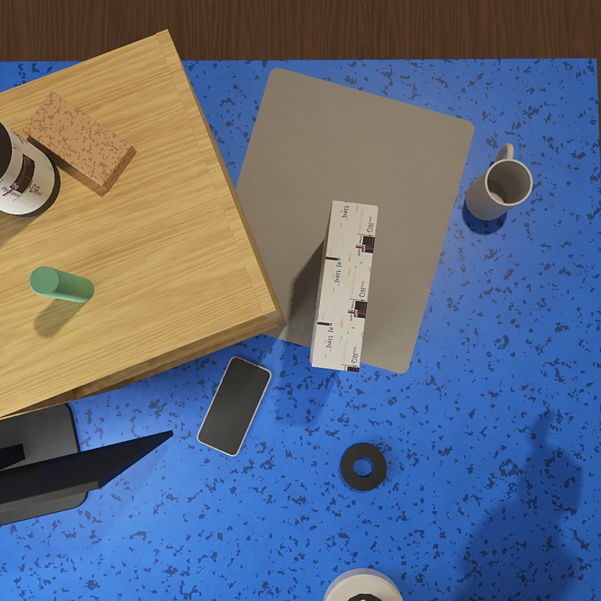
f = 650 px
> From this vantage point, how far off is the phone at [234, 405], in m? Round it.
1.01
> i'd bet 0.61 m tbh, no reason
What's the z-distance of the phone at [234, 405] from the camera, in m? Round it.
1.01
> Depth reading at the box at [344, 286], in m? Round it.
0.75
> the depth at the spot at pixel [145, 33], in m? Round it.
2.03
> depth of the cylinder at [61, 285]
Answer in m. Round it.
0.51
